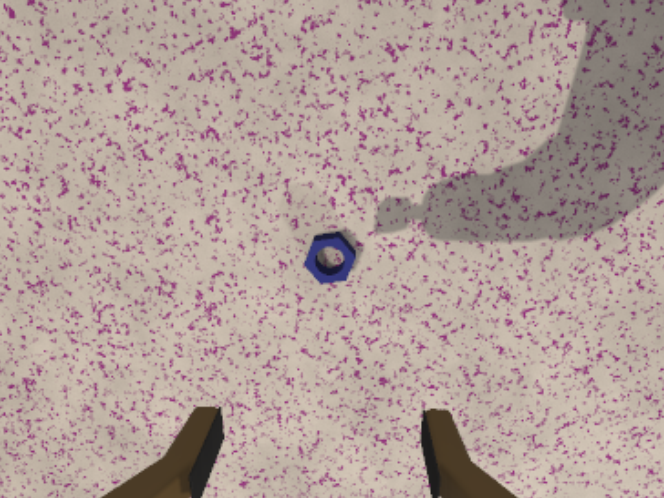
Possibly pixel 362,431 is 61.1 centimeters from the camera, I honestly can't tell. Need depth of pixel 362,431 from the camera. About 38.7 centimeters
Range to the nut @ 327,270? About 33.7 centimeters
